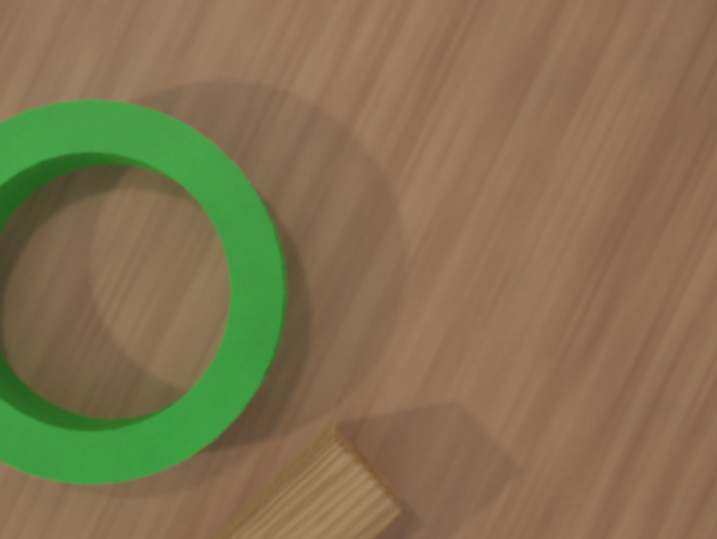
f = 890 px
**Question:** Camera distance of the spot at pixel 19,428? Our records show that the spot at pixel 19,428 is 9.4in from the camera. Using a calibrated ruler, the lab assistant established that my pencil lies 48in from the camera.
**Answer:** 9.4in

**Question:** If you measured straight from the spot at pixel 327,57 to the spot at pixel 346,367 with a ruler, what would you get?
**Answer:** around 3.7in

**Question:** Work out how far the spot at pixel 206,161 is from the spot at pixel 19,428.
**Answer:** around 3.5in

